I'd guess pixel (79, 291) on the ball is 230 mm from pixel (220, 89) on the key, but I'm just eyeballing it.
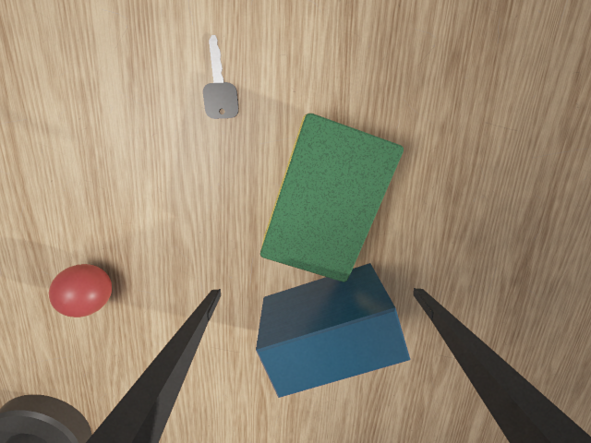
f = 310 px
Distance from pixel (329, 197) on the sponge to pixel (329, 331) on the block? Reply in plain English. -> In the real scene, pixel (329, 331) on the block and pixel (329, 197) on the sponge are separated by 86 mm, point to point.
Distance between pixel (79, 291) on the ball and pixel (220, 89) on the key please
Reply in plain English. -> Taking depth into account, pixel (79, 291) on the ball and pixel (220, 89) on the key are 173 mm apart.
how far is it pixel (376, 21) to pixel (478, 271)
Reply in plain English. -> As the crow flies, pixel (376, 21) to pixel (478, 271) is 208 mm.
